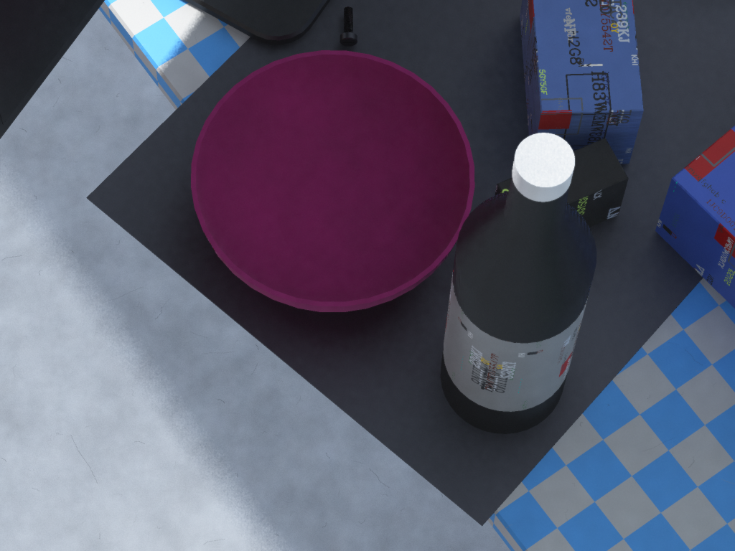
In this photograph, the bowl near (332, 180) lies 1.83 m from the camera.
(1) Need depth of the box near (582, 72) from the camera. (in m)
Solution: 1.77 m
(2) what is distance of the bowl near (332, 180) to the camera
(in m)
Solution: 1.83 m
